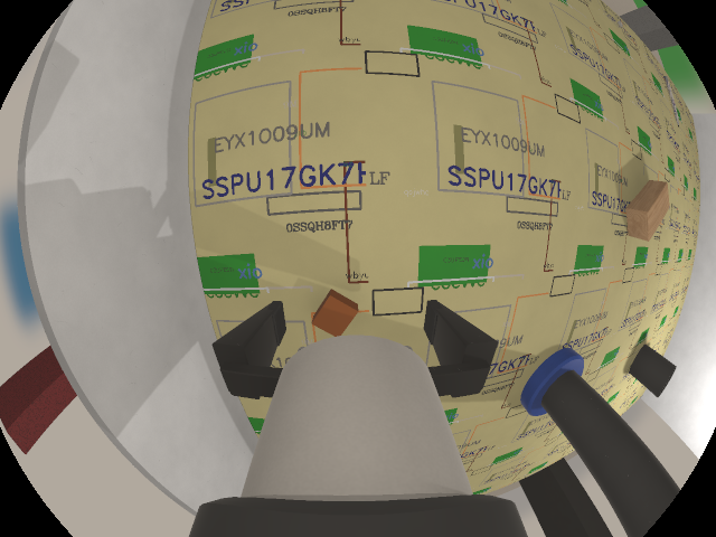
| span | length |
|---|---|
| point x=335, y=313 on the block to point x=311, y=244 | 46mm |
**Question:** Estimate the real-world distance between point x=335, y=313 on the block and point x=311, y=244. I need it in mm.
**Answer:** Based on your figure, 46mm.

